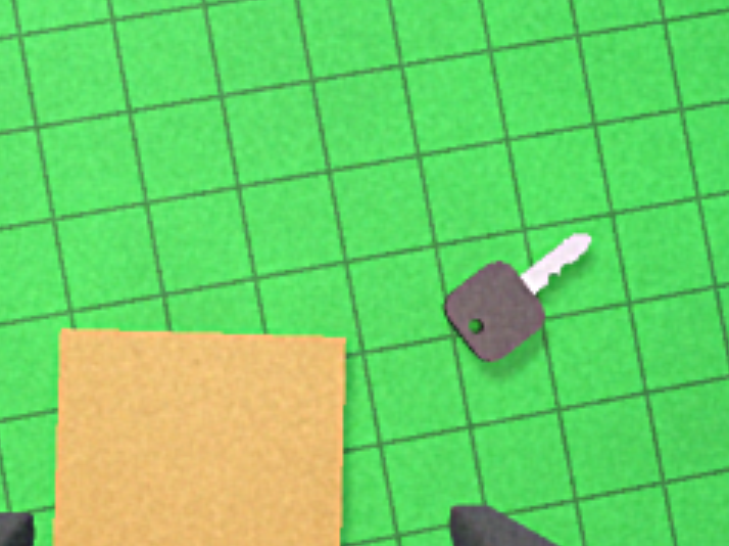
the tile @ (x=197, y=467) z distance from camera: 10.2 inches
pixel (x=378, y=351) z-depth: 10.8 inches
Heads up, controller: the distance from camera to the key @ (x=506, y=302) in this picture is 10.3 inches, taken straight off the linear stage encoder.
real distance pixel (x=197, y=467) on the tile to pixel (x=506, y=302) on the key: 3.5 inches
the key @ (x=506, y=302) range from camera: 10.3 inches
